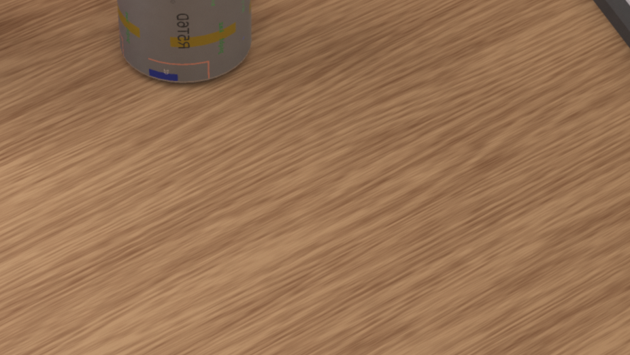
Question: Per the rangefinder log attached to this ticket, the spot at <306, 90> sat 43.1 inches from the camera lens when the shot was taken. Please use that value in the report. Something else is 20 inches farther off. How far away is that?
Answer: Going by the figure you gave, it's 63.1 inches.

